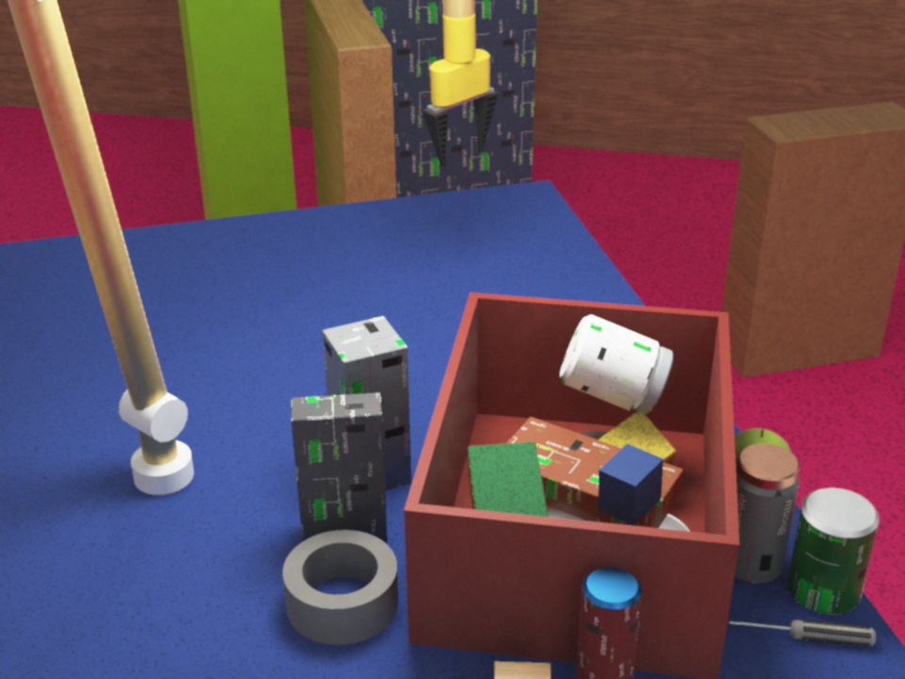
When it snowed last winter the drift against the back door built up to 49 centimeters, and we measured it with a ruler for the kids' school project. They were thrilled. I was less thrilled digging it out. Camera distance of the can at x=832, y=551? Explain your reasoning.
True size ≈ 12.7 cm
Opposite edges: (818, 612), (845, 489)
Size in pixels = sqrt((845 - 818)^2 + (612 - 489)^2) = 126 px
Focal length ≈ 1230 px
Distance from the camera = focal length * true size / size in pixels = 1230 * 12.7 / 126 = 124.0 cm
